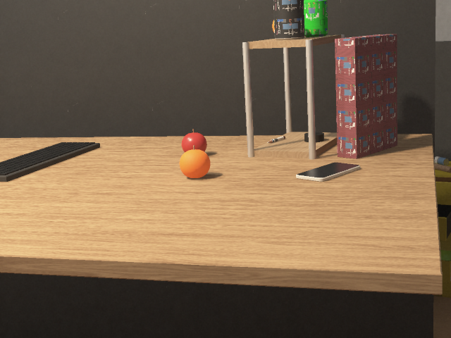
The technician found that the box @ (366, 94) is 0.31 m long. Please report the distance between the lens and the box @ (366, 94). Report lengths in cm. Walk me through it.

Actual size ≈ 31.0 cm, as given
Endpoints: (365, 36), (368, 154)
Size in pixels = √((368 − 365)² + (154 − 36)²) = 118 px
Focal length ≈ 700 px
Distance from the camera = focal length × actual size ÷ size in pixels = 700 × 31.0 ÷ 118 = 183.9 cm
